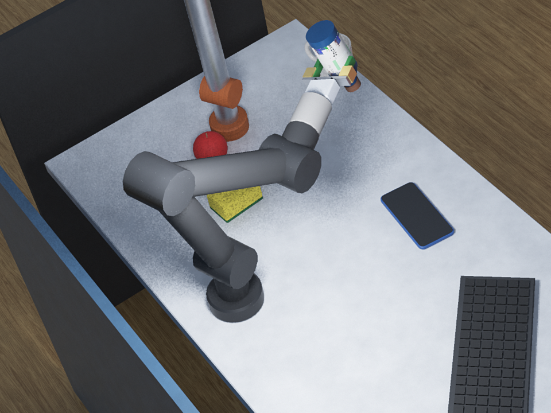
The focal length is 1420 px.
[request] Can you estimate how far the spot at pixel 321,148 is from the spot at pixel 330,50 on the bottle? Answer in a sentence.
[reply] That's roughly 0.35 m.
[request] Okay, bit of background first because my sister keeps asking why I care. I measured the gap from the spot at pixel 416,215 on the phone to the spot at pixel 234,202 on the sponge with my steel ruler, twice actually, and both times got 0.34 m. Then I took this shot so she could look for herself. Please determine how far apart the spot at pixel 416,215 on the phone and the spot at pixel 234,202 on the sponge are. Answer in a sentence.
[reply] It comes to 0.34 m.
